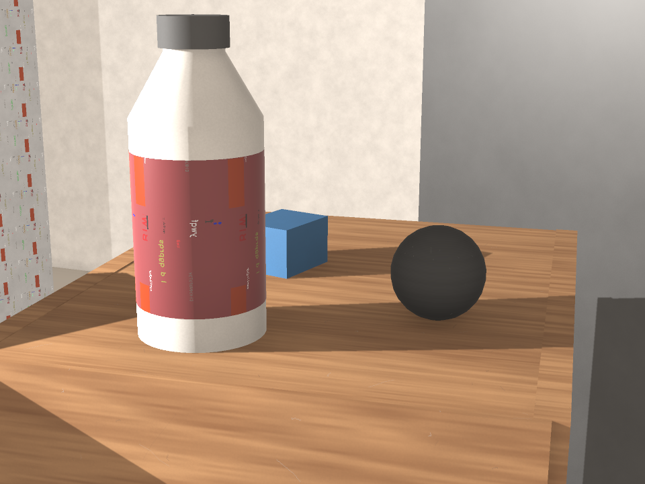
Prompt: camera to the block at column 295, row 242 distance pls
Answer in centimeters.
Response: 50.8 centimeters

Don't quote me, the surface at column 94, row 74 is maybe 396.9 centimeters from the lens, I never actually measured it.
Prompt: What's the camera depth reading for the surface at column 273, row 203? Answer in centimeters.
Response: 389.1 centimeters

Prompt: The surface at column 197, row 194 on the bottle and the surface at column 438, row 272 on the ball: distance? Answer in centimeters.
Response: 11.2 centimeters

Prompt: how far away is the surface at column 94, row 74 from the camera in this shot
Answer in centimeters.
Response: 404.2 centimeters

